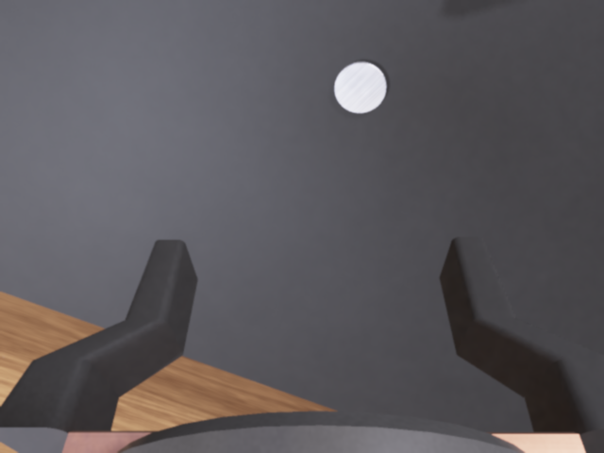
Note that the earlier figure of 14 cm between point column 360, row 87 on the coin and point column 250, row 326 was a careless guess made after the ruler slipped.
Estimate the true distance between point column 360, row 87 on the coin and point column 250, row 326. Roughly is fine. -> 17 cm
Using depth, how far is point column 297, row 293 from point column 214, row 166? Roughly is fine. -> Approximately 9 cm.
